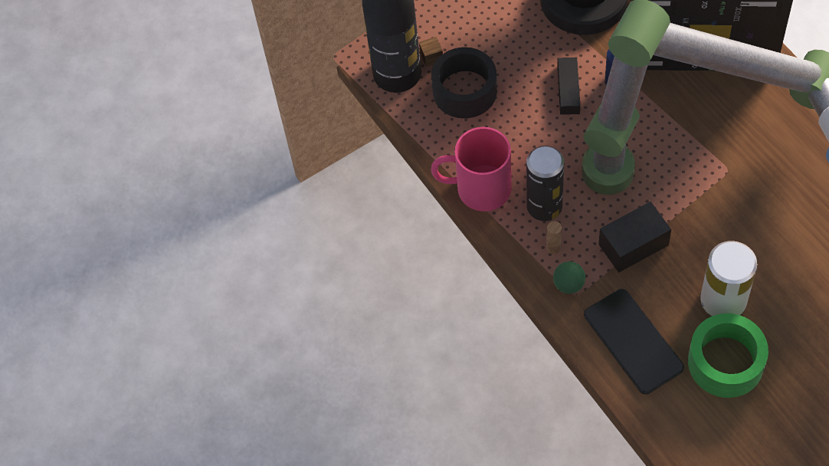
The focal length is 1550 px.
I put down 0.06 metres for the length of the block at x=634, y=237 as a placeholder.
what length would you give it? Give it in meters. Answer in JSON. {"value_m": 0.1}
